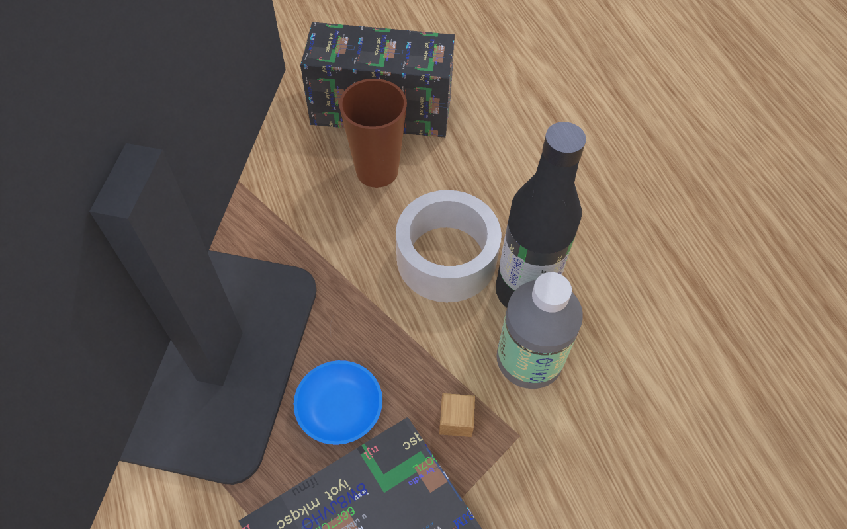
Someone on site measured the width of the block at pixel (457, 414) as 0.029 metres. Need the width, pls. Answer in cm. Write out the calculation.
Real size = 2.9 cm (from the question)
So the width is 2.9 cm.
